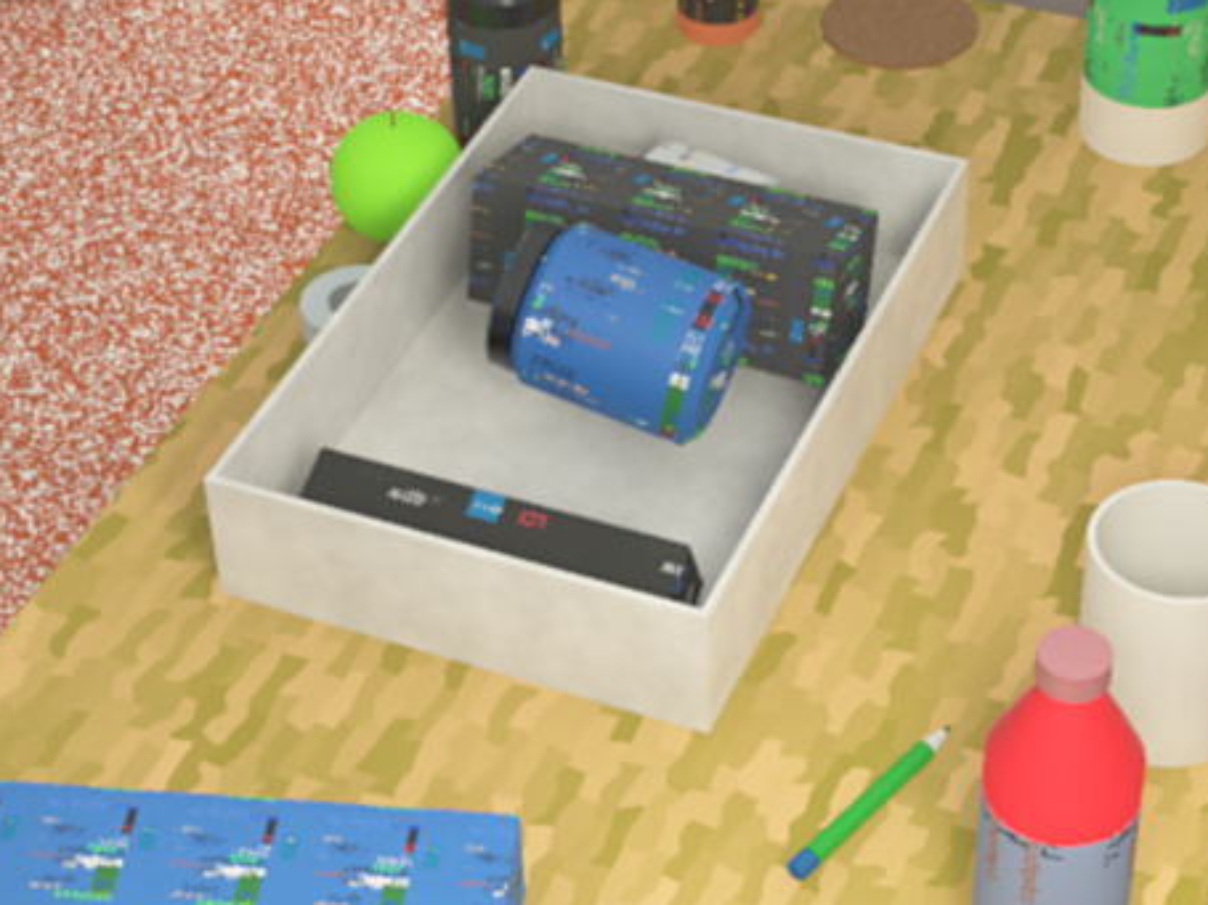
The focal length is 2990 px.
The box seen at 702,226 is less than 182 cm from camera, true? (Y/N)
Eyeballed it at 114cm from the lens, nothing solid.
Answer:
Y.
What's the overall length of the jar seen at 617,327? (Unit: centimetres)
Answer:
About 12 cm.
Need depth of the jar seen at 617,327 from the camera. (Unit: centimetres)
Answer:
About 146 cm.
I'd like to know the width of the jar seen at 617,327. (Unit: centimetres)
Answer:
About 8 cm.
